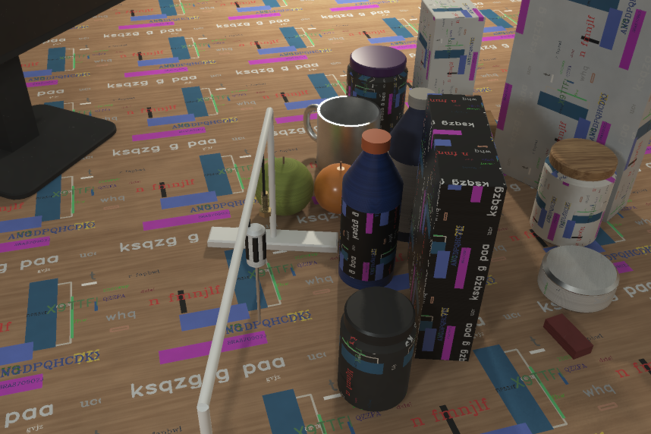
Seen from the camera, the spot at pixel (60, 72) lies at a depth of 48.1 inches.
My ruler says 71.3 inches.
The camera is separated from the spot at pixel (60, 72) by 71.3 inches.
